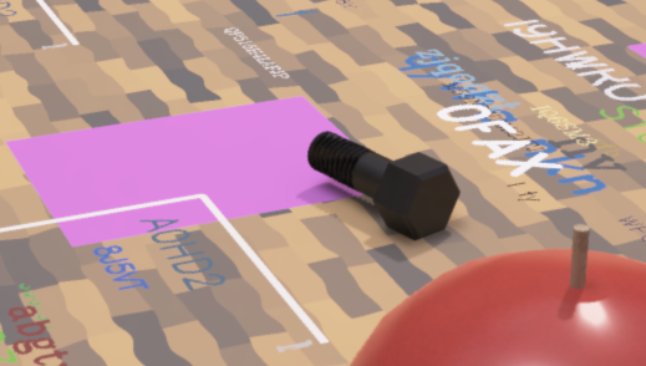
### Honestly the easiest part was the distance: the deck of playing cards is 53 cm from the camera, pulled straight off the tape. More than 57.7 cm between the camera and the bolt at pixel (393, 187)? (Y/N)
N.

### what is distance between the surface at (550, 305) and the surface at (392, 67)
~30.1 cm.

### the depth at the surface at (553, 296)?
~27.5 cm.

